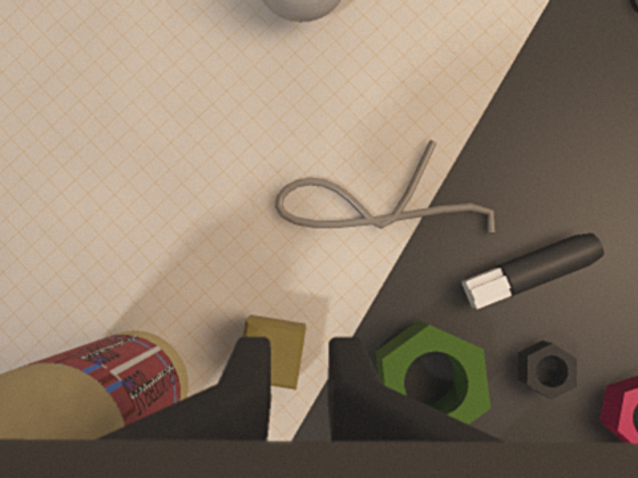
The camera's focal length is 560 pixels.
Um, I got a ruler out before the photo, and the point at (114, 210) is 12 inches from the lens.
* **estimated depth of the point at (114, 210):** 12 inches
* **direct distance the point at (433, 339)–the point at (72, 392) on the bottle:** 6.7 inches
